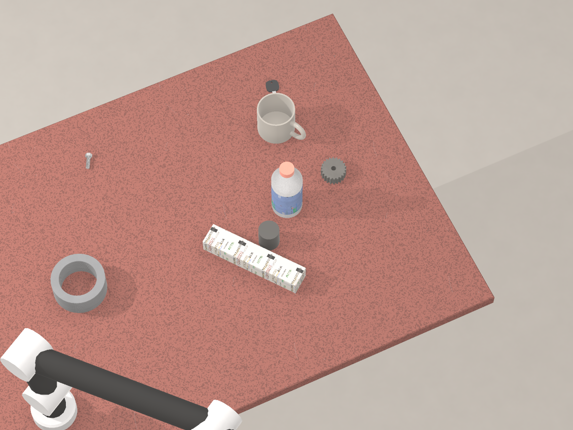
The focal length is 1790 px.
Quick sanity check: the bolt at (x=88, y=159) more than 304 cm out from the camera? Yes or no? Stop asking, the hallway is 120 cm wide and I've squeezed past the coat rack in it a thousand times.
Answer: yes
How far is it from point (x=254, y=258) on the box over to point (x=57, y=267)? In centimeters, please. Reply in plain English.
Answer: That's roughly 39 cm.
